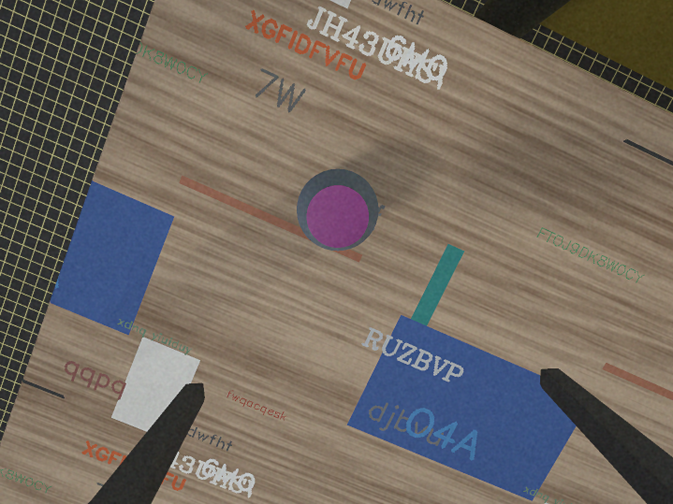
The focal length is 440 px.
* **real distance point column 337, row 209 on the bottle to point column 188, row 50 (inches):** 8
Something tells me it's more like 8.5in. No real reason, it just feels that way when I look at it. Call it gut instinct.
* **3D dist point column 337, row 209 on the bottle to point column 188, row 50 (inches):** 8
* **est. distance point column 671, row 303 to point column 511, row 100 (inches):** 8.3
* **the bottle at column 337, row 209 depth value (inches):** 8.3
